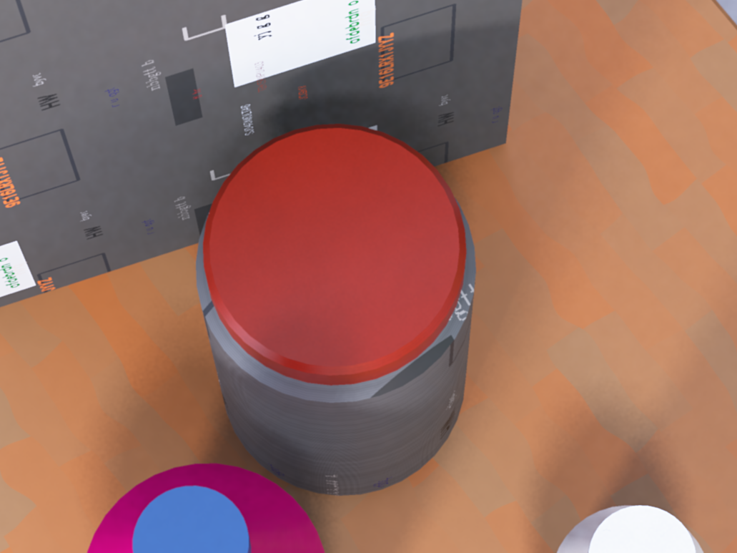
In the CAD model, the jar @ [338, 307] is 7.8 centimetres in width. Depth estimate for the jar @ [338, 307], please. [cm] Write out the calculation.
Actual span ≈ 7.8 cm (as stated)
Endpoints: (210, 340), (474, 277)
Apparent span = √((474 - 210)² + (340 - 277)²) = 271 px
Focal length ≈ 2770 px
Depth = focal length · actual span / apparent span = 2770 · 7.8 / 271 = 79.7 cm
